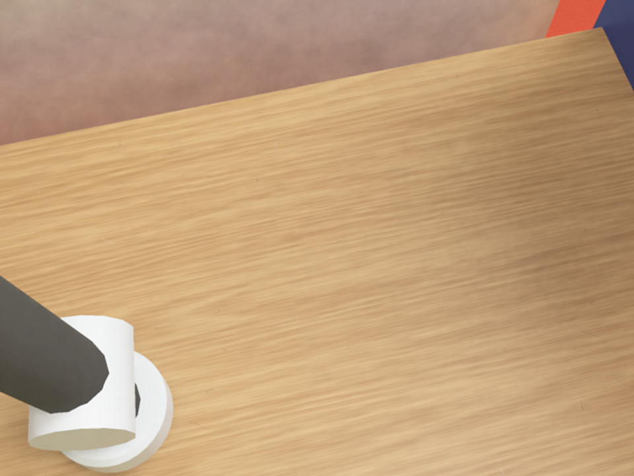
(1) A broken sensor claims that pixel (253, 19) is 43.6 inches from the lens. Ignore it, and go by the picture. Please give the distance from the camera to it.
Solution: About 30.1 inches.
